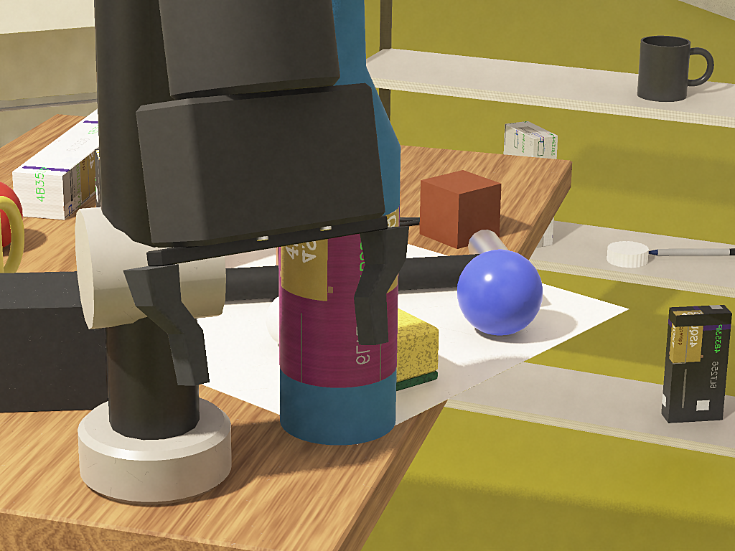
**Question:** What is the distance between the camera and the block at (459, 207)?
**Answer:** 148.2 cm.

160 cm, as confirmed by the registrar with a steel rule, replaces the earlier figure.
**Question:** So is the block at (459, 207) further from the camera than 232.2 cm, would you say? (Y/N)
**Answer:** N.

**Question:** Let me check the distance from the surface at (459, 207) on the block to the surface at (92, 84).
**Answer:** 145.7 cm.

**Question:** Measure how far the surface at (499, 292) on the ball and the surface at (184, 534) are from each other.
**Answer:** 37.3 cm.

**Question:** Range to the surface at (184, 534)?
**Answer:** 111.7 cm.

